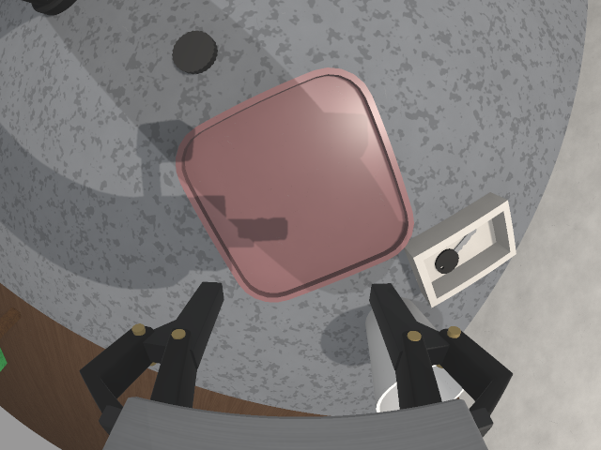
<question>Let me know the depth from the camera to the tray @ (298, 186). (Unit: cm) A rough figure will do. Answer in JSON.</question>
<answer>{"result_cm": 23}</answer>
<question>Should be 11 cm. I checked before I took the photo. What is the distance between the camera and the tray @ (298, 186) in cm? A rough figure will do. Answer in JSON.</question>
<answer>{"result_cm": 11}</answer>
